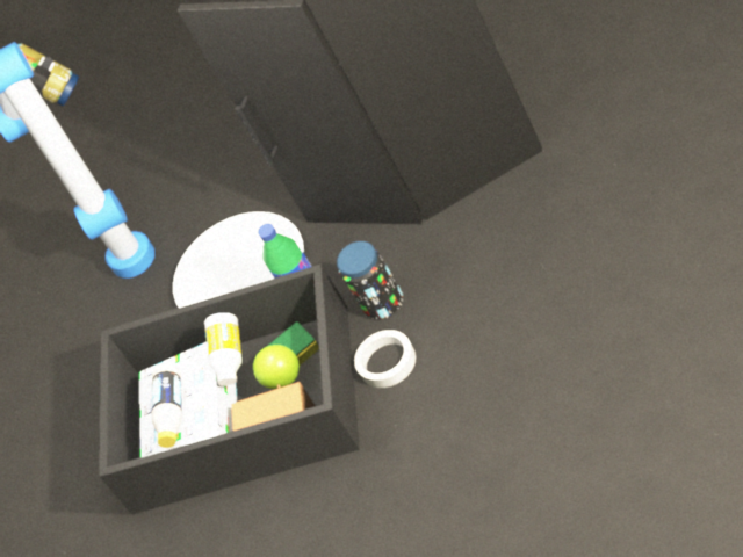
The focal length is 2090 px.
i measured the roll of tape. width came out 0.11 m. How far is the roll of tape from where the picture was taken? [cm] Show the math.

True size ≈ 11.0 cm (given)
Edges: (360, 374), (410, 343)
Size in the image = √((410 − 360)² + (374 − 343)²) = 59 px
Distance = focal length × true size / size in the image = 2090 × 11.0 / 59 = 389.7 cm
